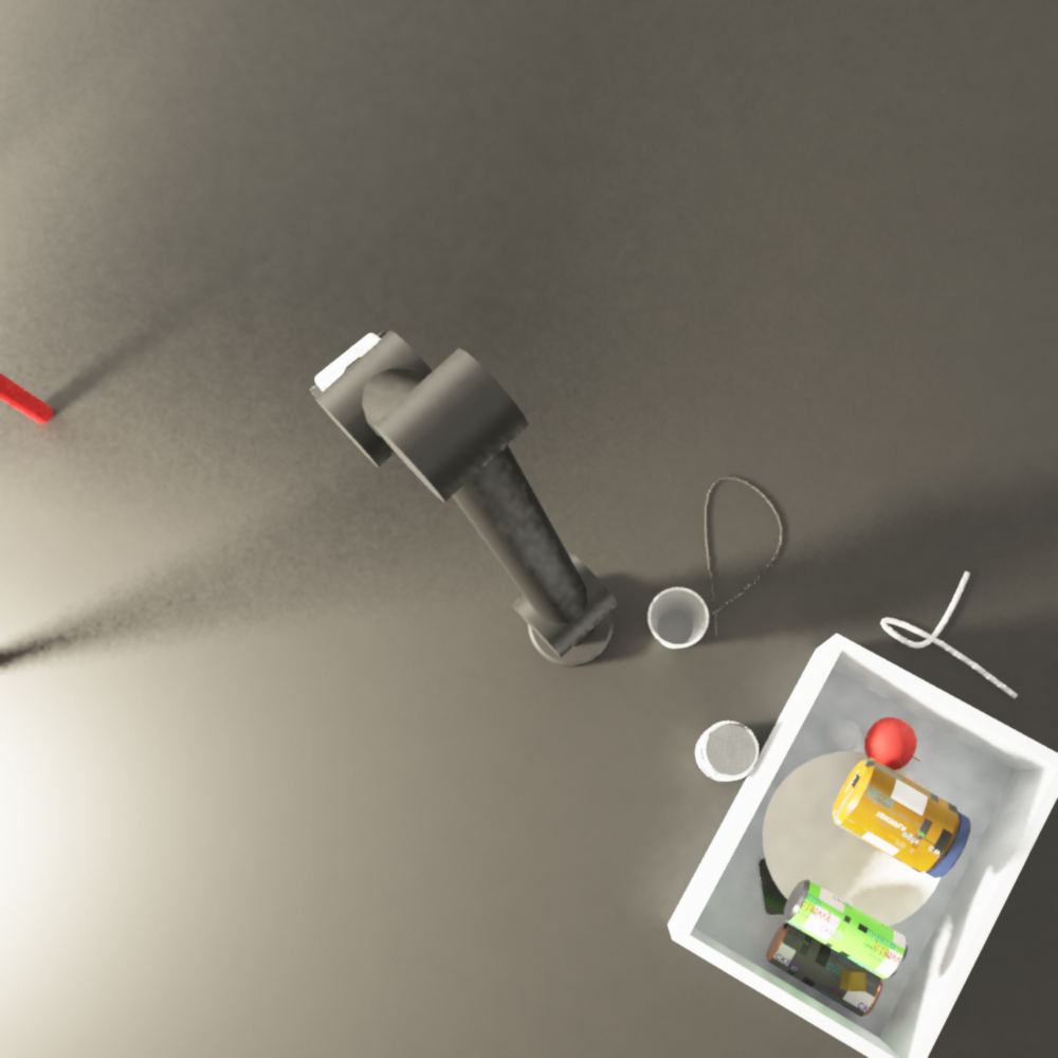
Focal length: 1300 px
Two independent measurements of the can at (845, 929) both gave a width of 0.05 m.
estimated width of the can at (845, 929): 0.05 m.
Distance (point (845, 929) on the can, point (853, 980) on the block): 0.11 m.
